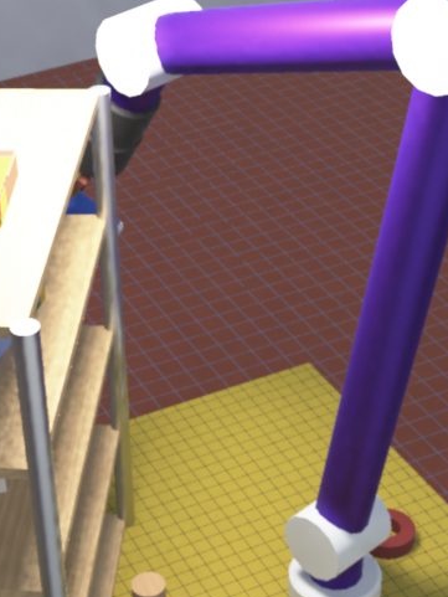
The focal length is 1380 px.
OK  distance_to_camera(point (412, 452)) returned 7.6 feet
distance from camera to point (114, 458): 4 feet.
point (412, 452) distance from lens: 7.6 feet.
